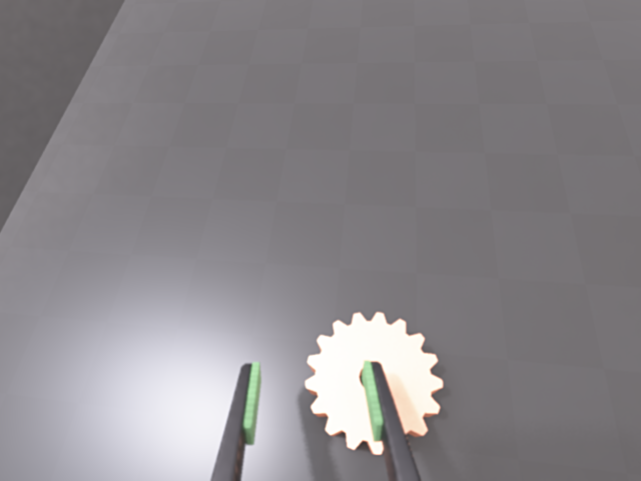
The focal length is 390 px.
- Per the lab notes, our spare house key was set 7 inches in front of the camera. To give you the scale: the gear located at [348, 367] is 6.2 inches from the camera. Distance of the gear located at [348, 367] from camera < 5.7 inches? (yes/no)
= No.
